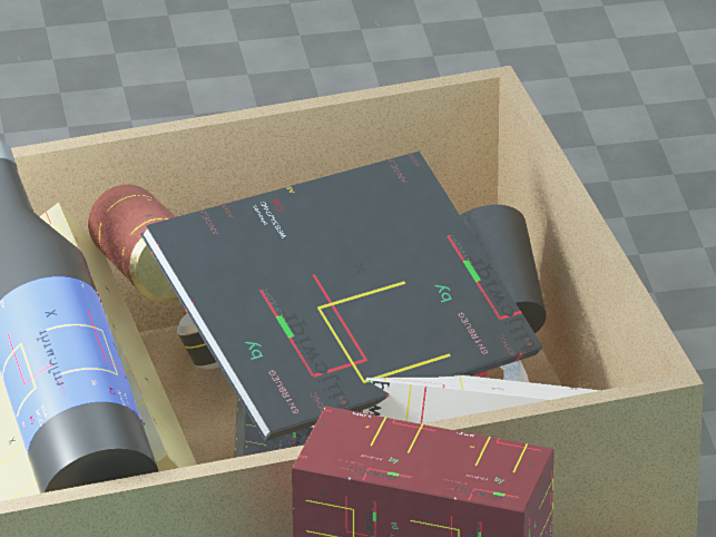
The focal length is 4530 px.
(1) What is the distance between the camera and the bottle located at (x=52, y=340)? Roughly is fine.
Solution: The distance between the lens and the bottle located at (x=52, y=340) is 290 centimeters.
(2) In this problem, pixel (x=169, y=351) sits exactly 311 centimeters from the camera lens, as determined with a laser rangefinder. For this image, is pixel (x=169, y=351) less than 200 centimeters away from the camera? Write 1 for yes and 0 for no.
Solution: 0
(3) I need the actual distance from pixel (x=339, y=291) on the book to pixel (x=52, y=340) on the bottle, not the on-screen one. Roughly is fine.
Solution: From pixel (x=339, y=291) on the book to pixel (x=52, y=340) on the bottle it is 21 centimeters.
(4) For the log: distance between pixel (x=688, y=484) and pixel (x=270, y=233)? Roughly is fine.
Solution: Straight-line distance, pixel (x=688, y=484) to pixel (x=270, y=233): 31 centimeters.
